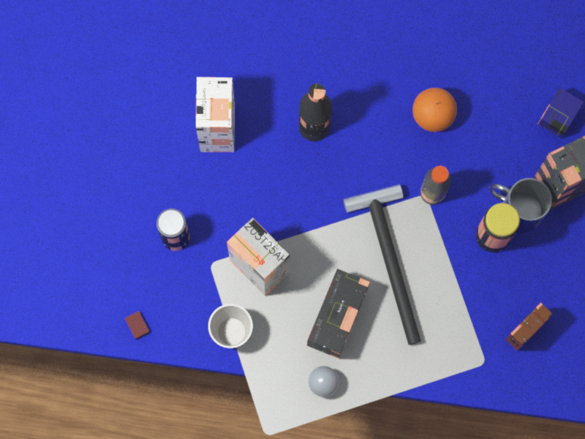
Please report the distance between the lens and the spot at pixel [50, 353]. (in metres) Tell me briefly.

Maybe 3.61 m.

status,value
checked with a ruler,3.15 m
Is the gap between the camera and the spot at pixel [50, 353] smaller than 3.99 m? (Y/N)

Y.

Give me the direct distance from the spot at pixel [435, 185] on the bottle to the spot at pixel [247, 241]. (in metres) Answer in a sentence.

I get 0.32 m.

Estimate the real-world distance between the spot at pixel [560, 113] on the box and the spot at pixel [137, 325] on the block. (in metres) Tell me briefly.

0.78 m

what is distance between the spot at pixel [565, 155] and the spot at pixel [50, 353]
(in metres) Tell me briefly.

Straight line: 1.15 m.

